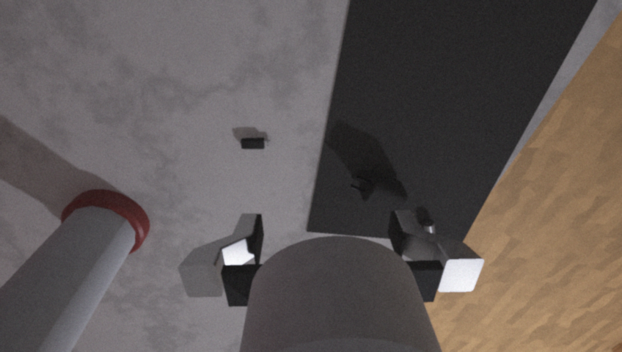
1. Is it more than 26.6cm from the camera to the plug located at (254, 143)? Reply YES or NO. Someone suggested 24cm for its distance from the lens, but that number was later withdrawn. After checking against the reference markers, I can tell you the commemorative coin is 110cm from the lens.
YES
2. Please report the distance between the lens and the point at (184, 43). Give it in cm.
roughly 27.5cm
